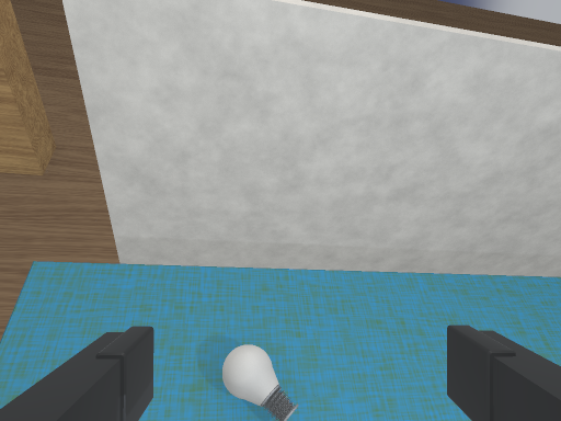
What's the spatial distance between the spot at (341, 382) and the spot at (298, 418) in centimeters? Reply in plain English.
Just about 6.1 cm.
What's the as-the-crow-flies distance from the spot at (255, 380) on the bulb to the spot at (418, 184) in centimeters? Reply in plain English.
Estimated: 60.7 cm.
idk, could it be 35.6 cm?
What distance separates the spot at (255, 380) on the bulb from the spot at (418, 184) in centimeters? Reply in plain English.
Around 60.7 cm.
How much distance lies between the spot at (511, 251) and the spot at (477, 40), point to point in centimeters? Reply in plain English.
My estimate is 70.2 cm.
